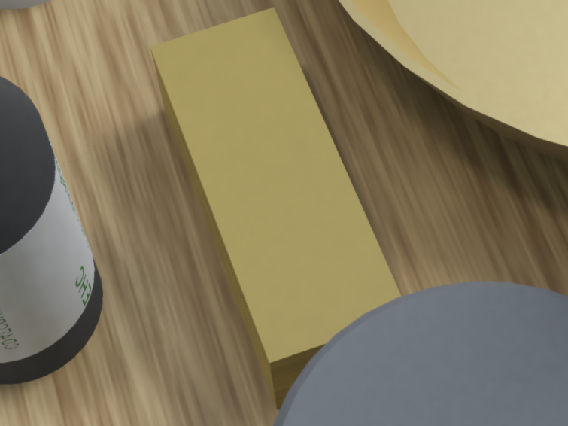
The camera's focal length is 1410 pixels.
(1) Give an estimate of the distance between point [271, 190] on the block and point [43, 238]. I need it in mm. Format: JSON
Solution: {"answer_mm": 68}
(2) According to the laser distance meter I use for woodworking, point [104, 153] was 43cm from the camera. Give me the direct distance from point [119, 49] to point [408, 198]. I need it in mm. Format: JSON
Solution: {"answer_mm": 106}
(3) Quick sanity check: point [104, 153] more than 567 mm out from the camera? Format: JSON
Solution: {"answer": false}
